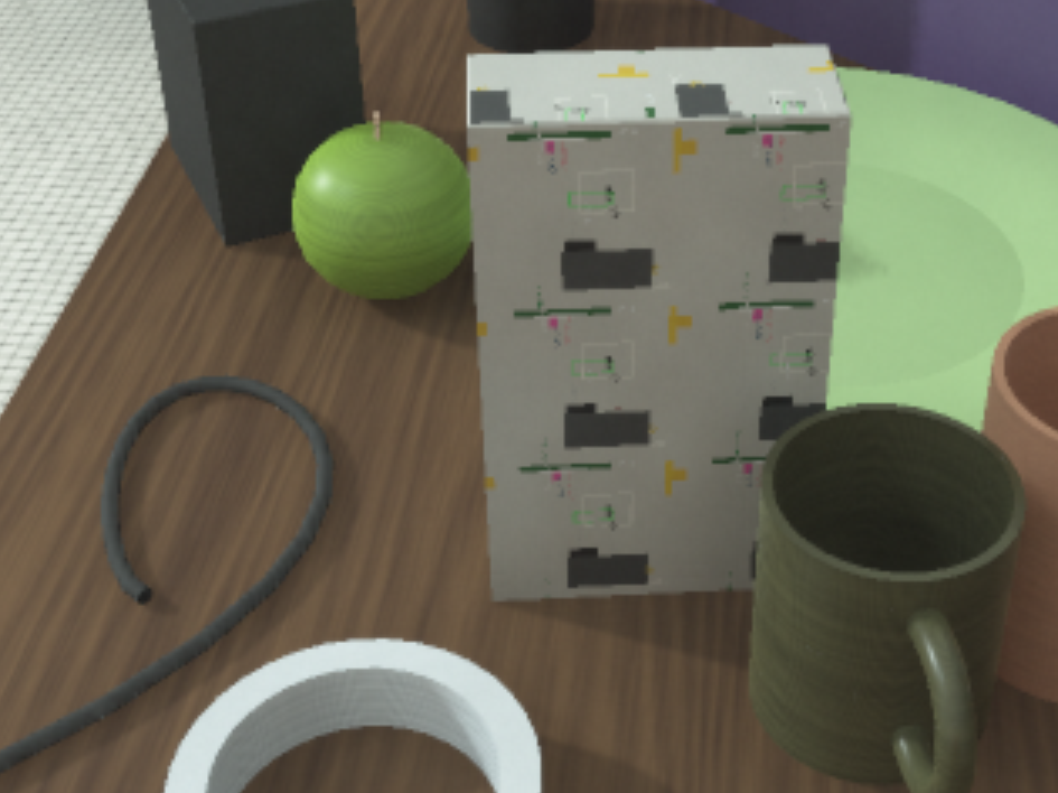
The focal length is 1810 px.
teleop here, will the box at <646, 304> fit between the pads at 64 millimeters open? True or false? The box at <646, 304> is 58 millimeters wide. true
